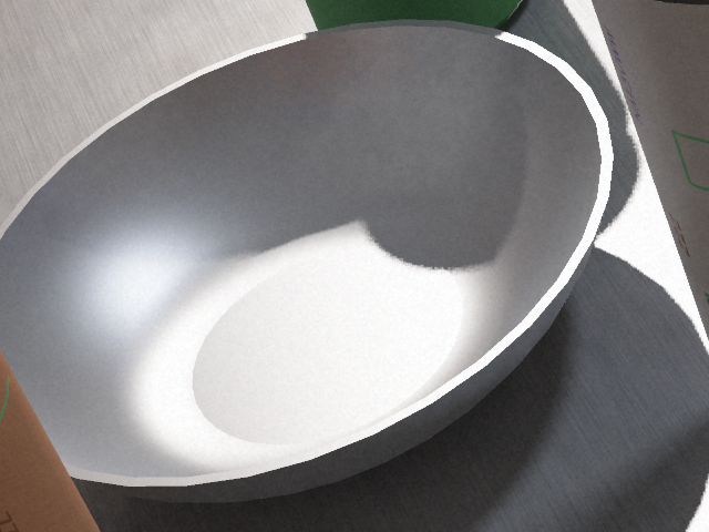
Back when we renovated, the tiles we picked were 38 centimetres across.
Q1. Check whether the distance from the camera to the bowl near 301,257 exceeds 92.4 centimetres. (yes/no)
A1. No.

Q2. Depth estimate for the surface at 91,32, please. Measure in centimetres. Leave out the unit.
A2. 92.9

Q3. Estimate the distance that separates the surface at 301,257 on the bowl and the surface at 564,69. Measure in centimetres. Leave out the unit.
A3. 9.6

